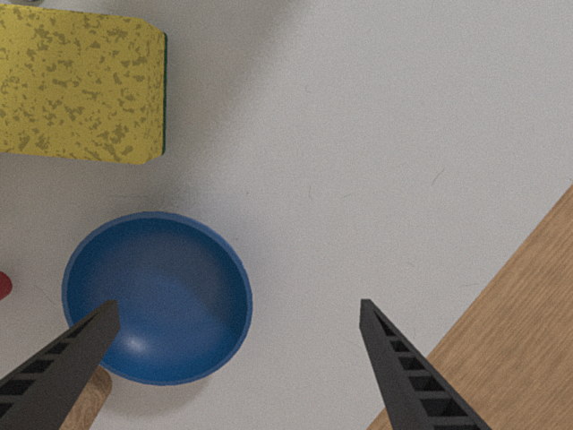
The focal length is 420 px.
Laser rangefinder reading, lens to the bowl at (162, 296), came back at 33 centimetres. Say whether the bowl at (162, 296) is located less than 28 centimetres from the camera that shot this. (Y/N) N
